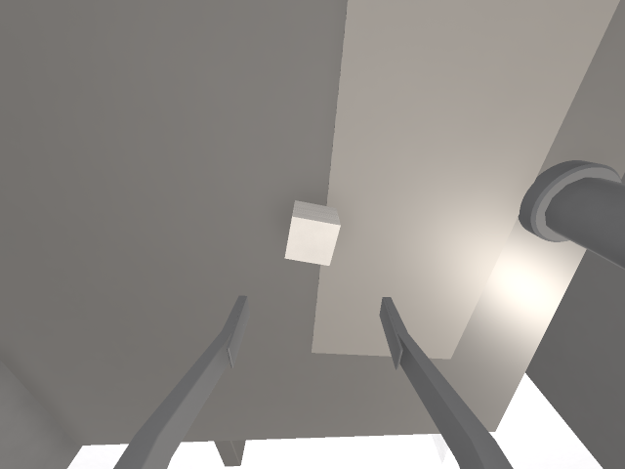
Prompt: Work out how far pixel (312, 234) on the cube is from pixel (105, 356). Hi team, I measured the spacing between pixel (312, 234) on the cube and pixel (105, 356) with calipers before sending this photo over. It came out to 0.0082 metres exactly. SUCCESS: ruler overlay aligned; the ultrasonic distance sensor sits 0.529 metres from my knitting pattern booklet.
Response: About 0.419 metres, going by the photo. Is 0.0082 metres a typo?

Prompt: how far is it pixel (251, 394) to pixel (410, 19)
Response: 0.564 metres

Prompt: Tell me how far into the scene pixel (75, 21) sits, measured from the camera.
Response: 0.217 metres

